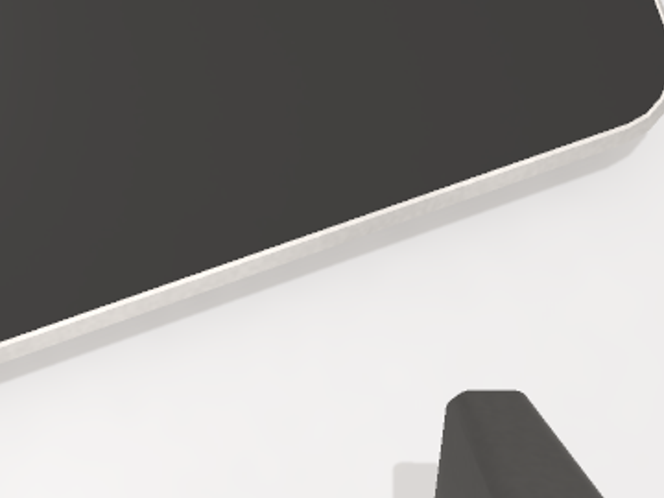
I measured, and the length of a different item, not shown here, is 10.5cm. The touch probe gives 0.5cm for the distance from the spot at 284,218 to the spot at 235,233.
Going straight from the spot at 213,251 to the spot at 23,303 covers 1.8cm.
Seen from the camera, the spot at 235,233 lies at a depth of 10.9cm.
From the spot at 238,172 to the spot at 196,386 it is 2.1cm.
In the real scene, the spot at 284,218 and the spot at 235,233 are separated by 0.5cm, point to point.
